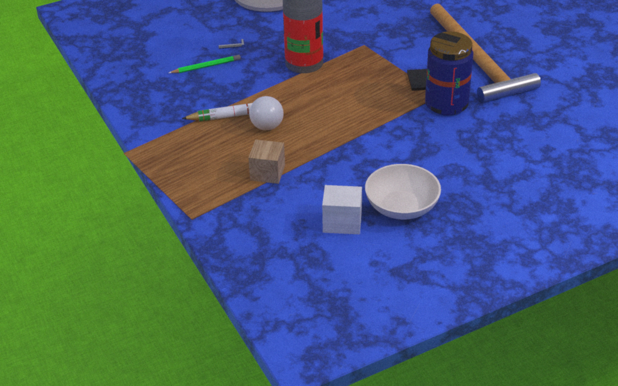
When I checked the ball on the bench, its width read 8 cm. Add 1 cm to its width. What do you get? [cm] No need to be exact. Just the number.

9

